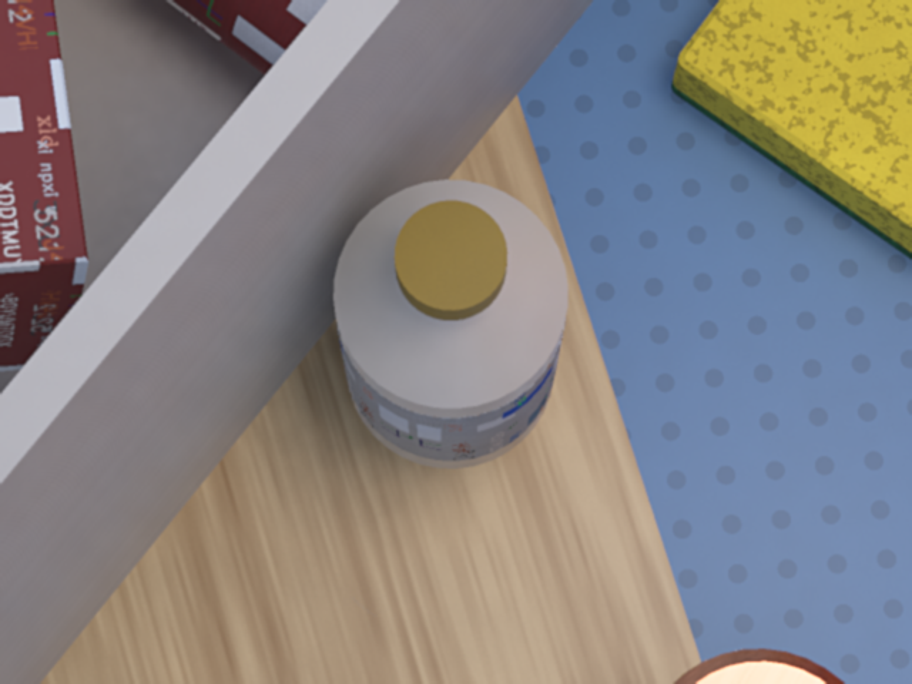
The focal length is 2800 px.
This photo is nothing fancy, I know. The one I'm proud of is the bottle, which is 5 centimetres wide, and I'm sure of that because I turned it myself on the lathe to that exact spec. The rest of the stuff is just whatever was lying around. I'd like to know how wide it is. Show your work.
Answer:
Actual size ≈ 5.0 cm (as stated)
No estimate is needed, so the answer is 5.0 cm.
